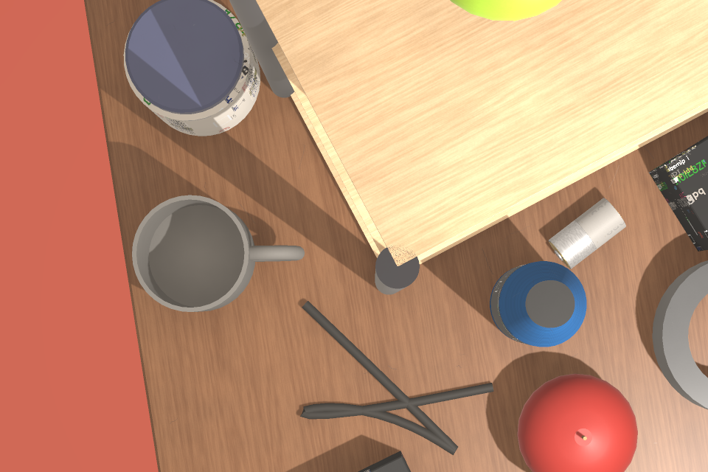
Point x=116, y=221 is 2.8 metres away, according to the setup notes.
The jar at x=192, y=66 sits 1.63 metres from the camera.
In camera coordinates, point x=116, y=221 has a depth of 2.8 metres.
